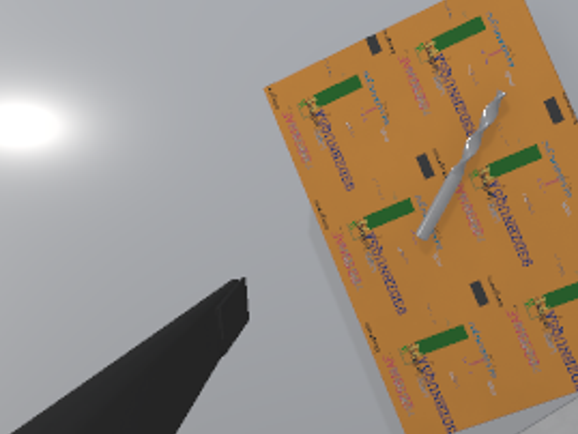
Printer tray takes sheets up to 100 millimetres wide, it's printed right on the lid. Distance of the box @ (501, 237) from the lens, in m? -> around 0.307 meters
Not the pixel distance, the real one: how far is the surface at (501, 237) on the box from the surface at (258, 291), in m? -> around 0.247 meters
